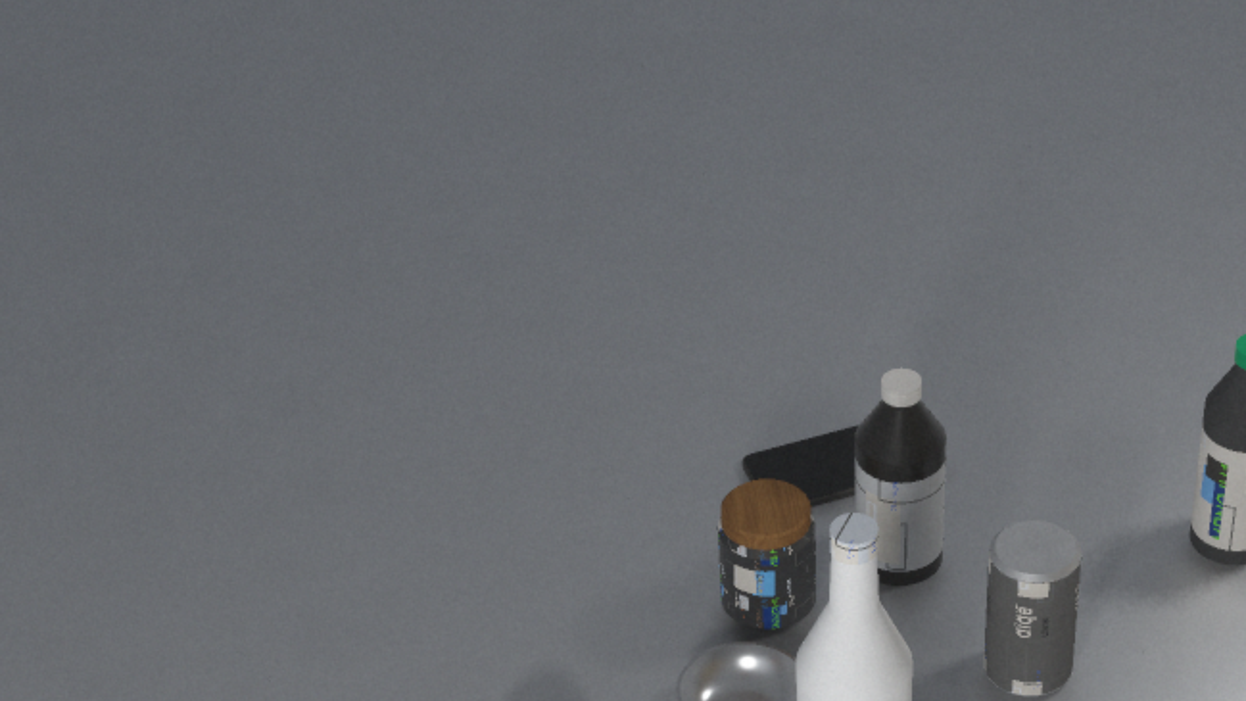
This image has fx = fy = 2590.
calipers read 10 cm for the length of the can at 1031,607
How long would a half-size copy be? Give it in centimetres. Going by the figure you gave, it's 5 cm.
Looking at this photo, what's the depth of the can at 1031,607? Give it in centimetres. The depth is 142 cm.
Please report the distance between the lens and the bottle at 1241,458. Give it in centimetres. It's 149 cm away.
